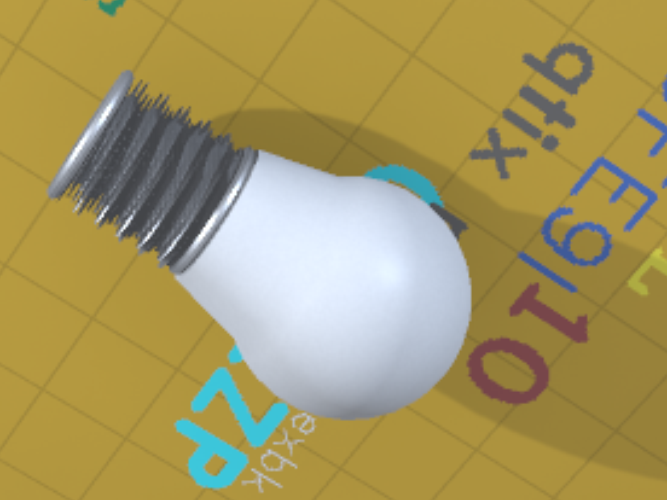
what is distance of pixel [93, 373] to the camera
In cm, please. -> 26.9 cm.
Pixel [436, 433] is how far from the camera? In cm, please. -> 27.3 cm.
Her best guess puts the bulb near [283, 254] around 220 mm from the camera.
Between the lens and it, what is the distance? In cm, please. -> 21.8 cm.
